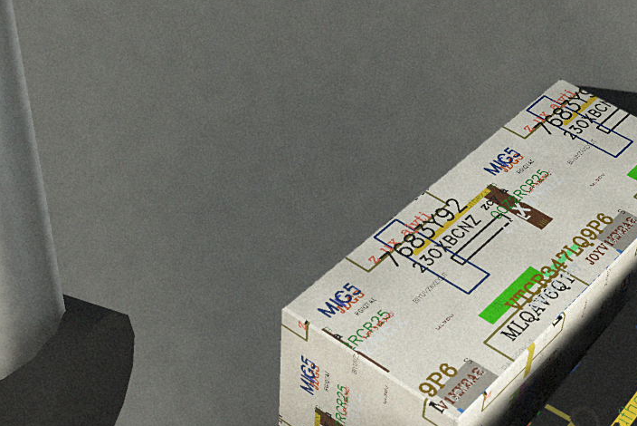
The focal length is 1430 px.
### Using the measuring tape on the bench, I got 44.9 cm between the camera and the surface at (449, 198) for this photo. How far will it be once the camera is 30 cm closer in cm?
14.9 cm.

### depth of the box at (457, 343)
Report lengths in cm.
40.5 cm.

